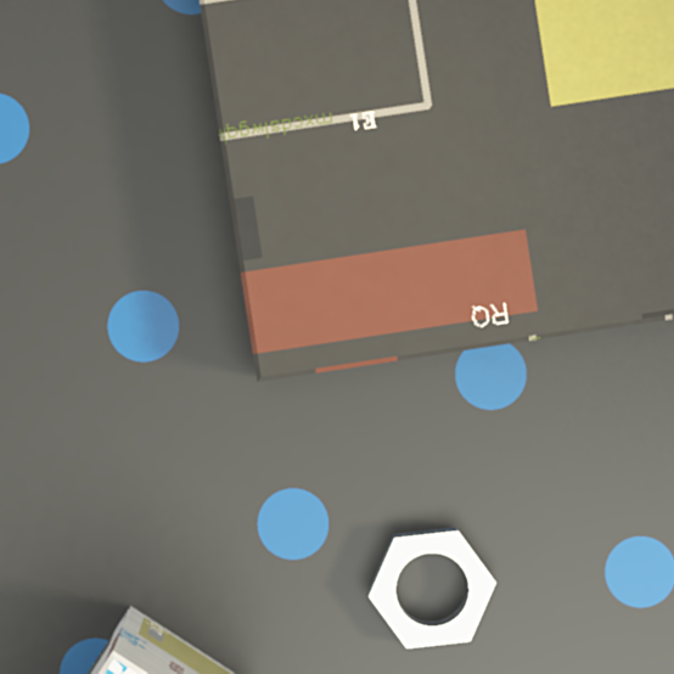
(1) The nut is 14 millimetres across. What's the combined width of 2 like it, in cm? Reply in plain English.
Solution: That comes to 2.8 centimetres.
